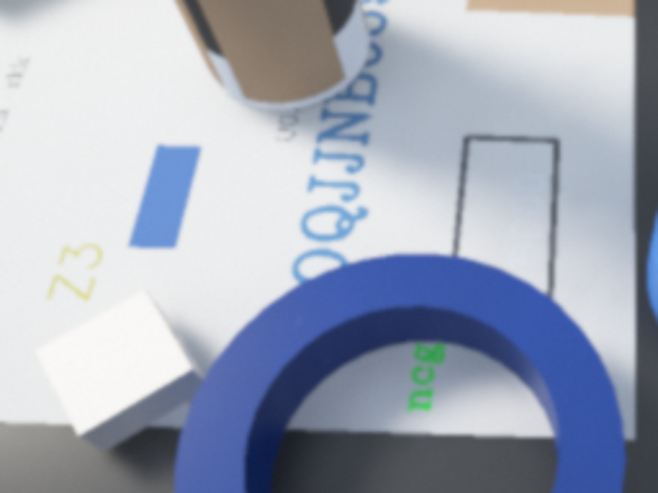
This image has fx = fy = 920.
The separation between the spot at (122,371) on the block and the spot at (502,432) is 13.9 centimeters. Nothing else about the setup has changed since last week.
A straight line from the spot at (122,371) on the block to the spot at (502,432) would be 13.9 centimeters long.
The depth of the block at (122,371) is 36.3 centimeters.
